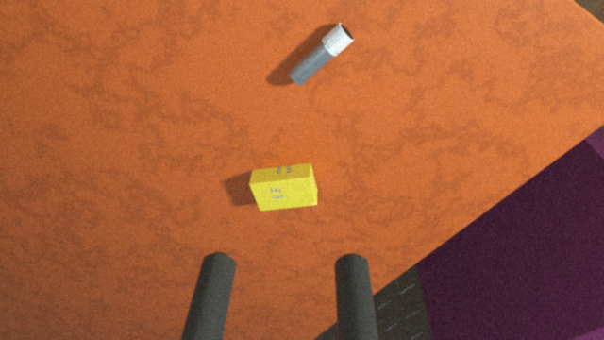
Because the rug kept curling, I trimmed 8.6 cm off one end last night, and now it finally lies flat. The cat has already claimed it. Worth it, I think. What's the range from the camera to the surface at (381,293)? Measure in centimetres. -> approx. 234.2 cm
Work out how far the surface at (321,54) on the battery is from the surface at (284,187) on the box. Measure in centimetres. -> approx. 17.7 cm
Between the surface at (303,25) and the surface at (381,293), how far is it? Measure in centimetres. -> approx. 227.6 cm
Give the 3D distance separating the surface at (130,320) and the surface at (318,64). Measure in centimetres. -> approx. 73.5 cm
